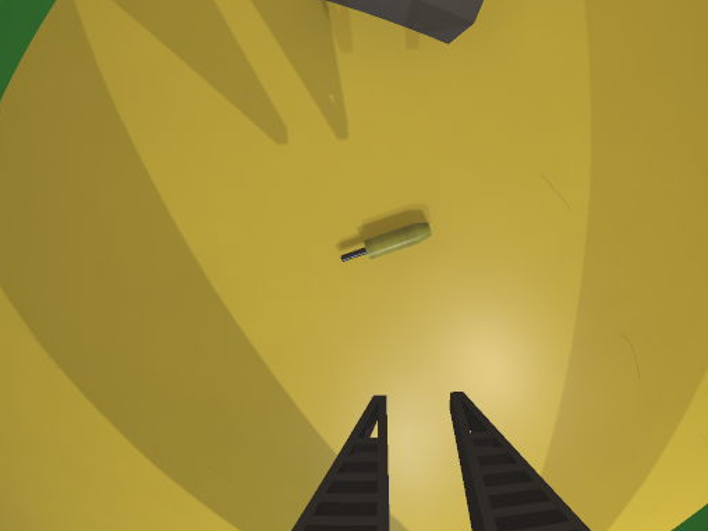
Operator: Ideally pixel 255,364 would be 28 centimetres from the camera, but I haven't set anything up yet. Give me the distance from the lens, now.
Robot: 24.8 centimetres
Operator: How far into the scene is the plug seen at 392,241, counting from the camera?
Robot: 20.7 centimetres
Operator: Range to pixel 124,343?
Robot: 24.8 centimetres
